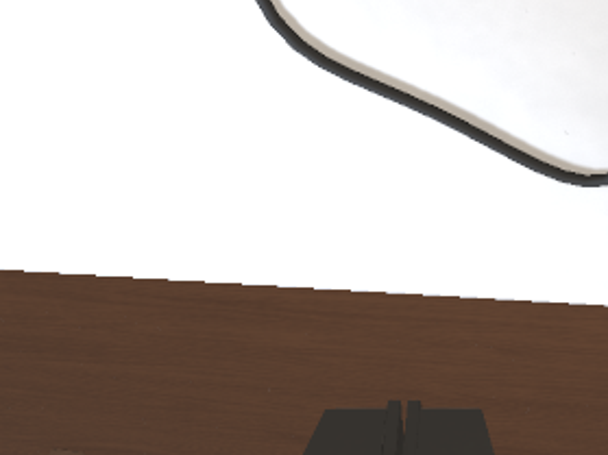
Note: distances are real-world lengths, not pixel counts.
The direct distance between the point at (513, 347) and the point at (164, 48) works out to 69.7 inches.
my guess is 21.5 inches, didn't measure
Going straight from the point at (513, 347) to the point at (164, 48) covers 69.7 inches.
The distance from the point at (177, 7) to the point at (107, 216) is 7.5 inches.
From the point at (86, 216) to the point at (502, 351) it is 65.6 inches.
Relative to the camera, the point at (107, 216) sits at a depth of 28.9 inches.
